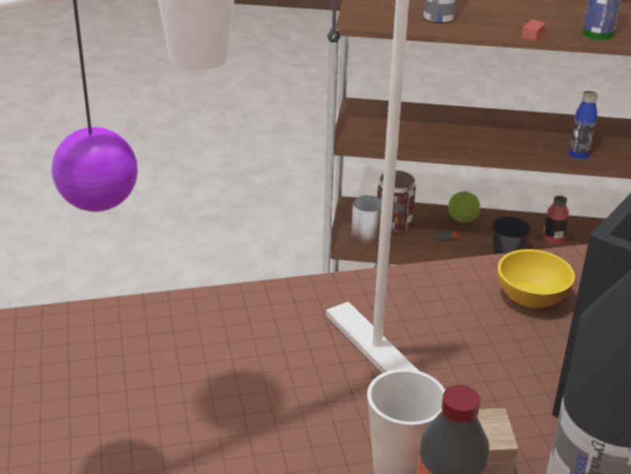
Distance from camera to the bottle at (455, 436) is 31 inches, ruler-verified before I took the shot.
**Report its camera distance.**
31 inches.

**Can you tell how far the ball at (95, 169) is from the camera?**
29.3 inches.

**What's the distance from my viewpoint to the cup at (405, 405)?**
36.6 inches.

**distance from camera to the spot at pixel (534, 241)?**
90.8 inches.

